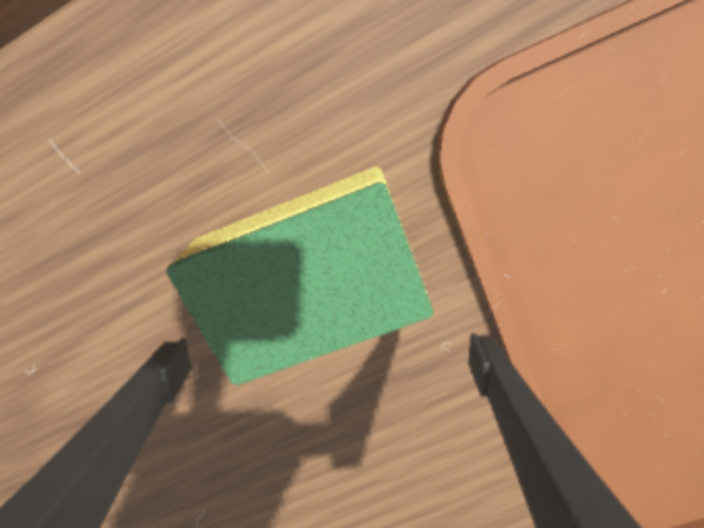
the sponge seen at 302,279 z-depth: 17.9 centimeters
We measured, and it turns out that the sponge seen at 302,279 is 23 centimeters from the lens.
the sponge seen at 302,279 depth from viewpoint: 23 centimeters
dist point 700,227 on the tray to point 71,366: 39.7 centimeters
